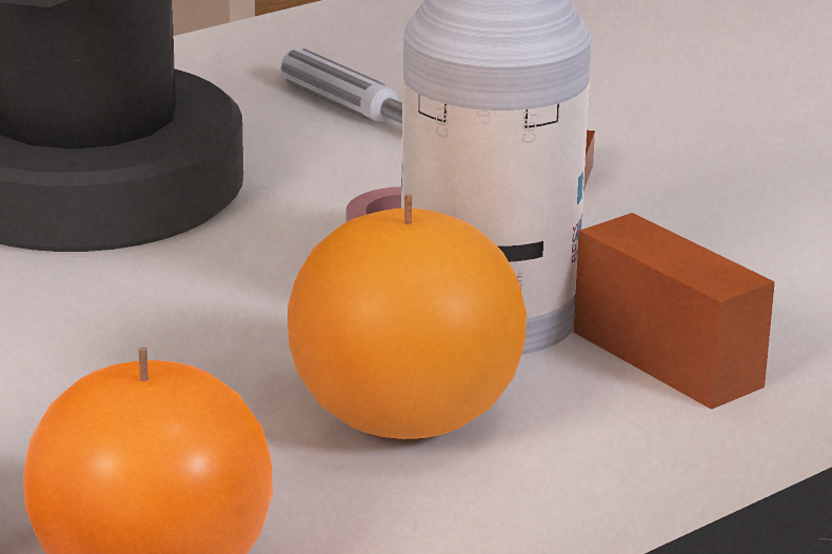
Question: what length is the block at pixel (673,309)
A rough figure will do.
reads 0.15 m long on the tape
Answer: 0.15 m

